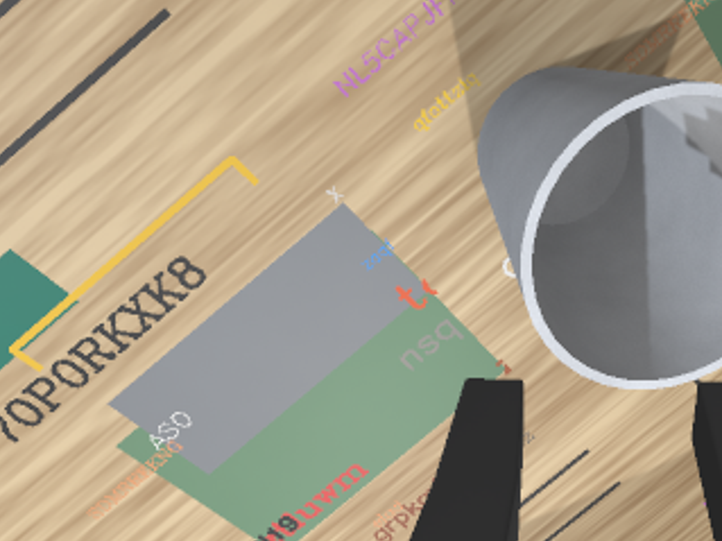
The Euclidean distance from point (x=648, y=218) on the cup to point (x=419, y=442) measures 13.5 centimetres.
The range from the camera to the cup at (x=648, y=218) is 28.5 centimetres.
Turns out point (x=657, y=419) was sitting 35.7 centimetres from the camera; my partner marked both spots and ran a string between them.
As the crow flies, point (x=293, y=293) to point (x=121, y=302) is 5.7 centimetres.
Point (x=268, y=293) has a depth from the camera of 31.5 centimetres.
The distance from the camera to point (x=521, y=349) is 33.5 centimetres.
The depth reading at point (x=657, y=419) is 35.7 centimetres.
